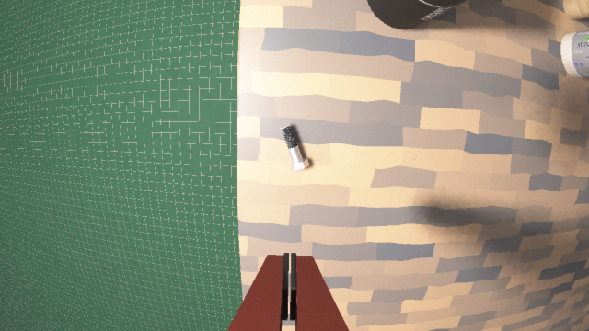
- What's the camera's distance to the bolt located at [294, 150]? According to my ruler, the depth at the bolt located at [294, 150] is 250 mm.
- 250 mm
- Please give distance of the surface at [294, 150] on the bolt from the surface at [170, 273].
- 1319 mm
